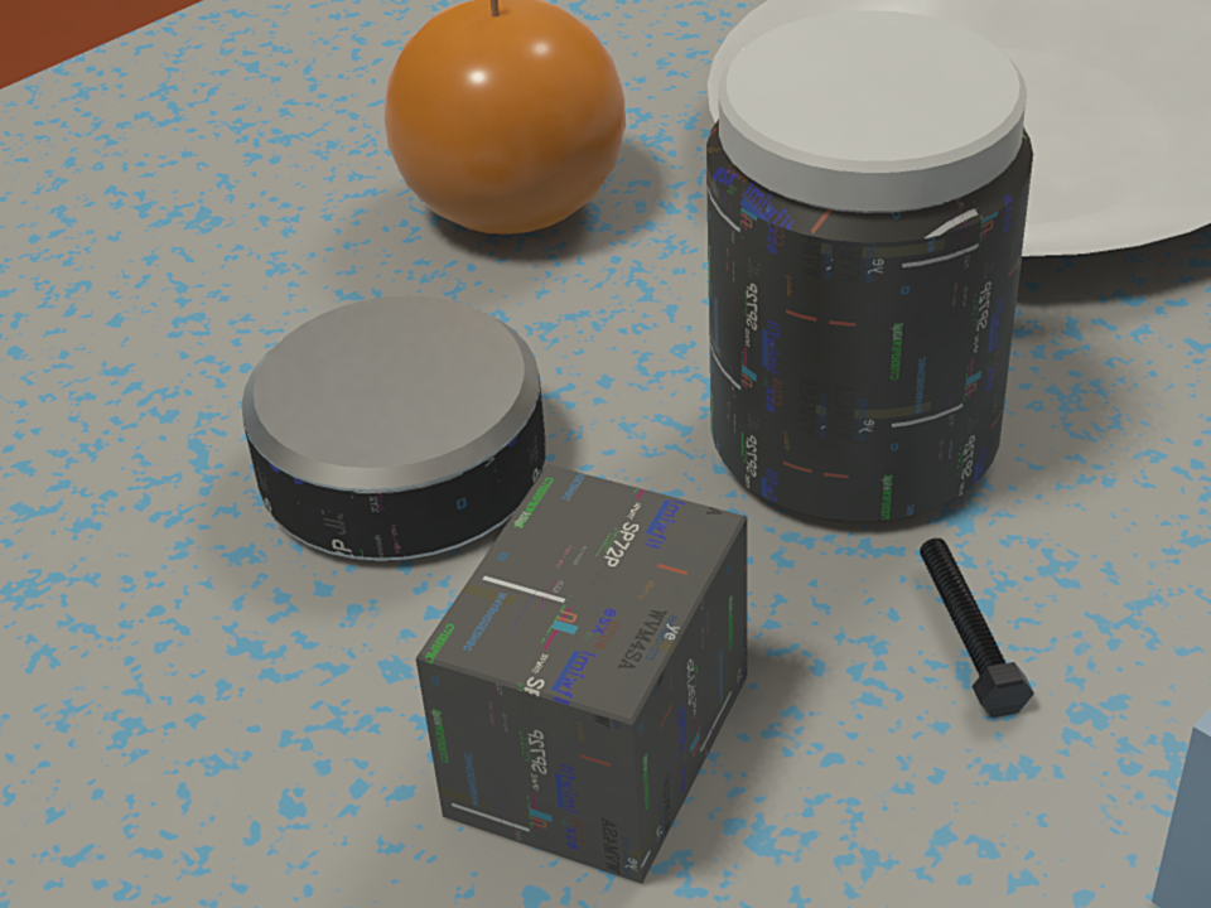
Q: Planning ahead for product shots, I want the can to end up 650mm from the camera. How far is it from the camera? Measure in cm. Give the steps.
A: True size ~ 8.2 cm
Opposite edges: (250, 452), (542, 403)
Size in the image = sqrt((542 - 250)**2 + (452 - 403)**2) = 296 px
Focal length ~ 1900 px
Depth = focal length * true size / size in the image = 1900 * 8.2 / 296 = 52.6 cm
